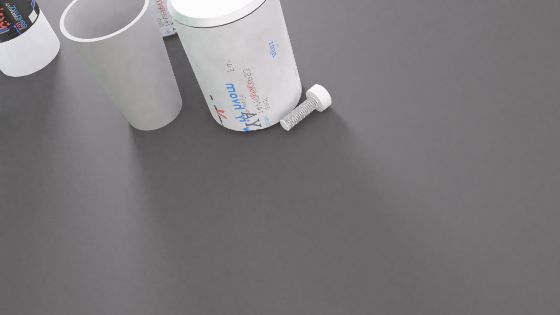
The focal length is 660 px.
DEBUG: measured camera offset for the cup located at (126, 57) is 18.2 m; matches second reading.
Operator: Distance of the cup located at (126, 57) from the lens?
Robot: I think there's been a mix-up: it looks like 18.2 inches, not 18.2 m.
